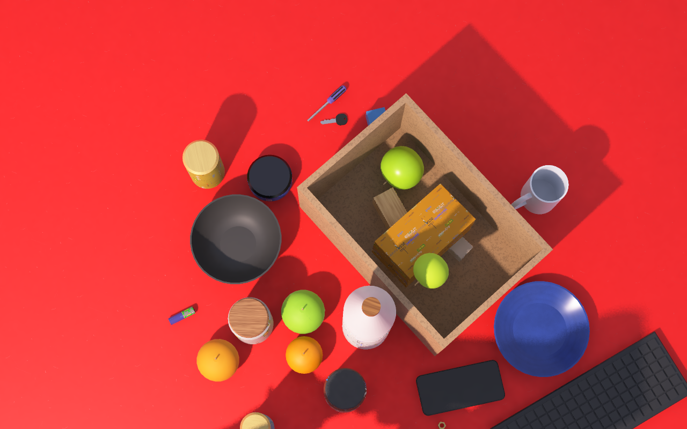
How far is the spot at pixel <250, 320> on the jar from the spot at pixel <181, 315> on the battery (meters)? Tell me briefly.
Roughly 0.17 m in a straight line.
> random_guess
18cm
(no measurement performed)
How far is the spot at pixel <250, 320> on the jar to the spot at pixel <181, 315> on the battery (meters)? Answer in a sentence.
The distance is about 0.17 m.
